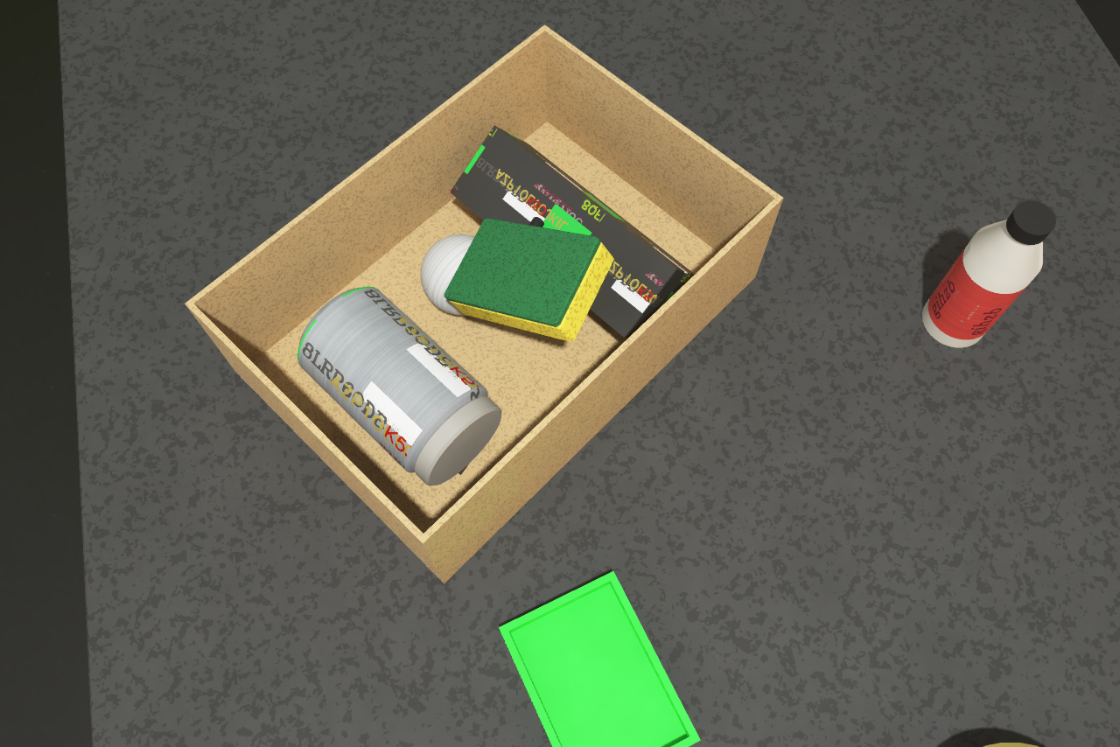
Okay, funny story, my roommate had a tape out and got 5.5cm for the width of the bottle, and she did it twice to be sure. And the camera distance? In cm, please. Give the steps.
Real span ≈ 5.5 cm (as stated)
Endpoints: (964, 249), (1018, 296)
Apparent span = sqrt((1018 - 964)^2 + (296 - 249)^2) = 72 px
Focal length ≈ 940 px
Depth = focal length * real span / apparent span = 940 * 5.5 / 72 = 71.8 cm
